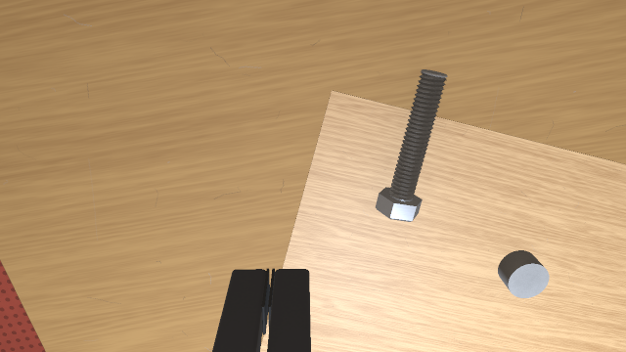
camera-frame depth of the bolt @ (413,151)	34.9 cm
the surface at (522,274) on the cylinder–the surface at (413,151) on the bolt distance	15.4 cm
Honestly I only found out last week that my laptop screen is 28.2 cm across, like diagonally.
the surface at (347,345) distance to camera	44.4 cm
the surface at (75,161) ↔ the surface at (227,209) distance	12.2 cm
